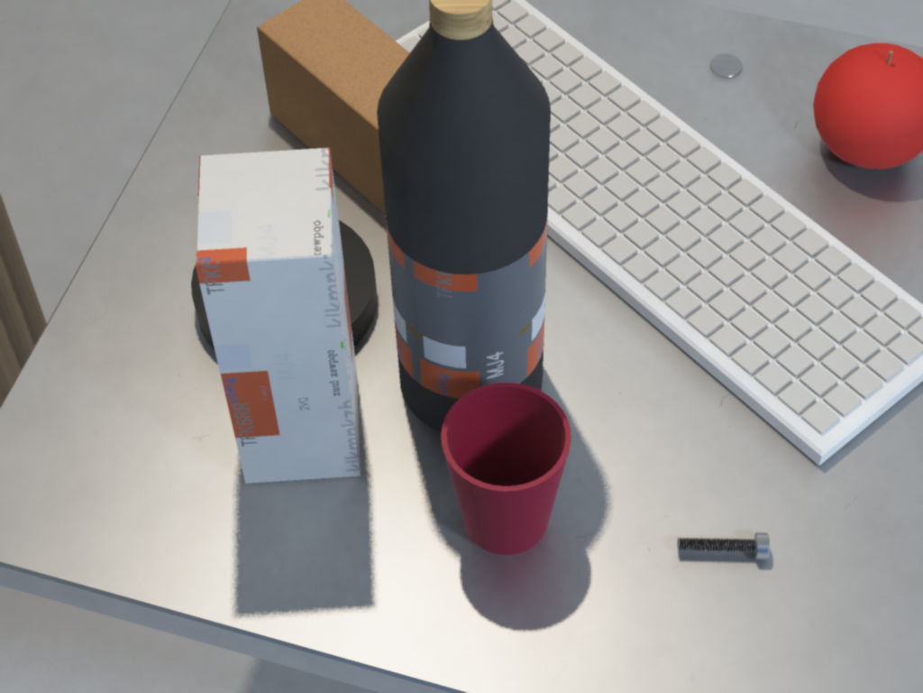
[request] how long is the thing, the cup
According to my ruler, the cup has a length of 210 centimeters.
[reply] It looks closer to 9.7 centimeters, so I'd double-check that 210 centimeters.
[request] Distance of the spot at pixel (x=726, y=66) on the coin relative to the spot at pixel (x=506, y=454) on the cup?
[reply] roughly 37.6 centimeters
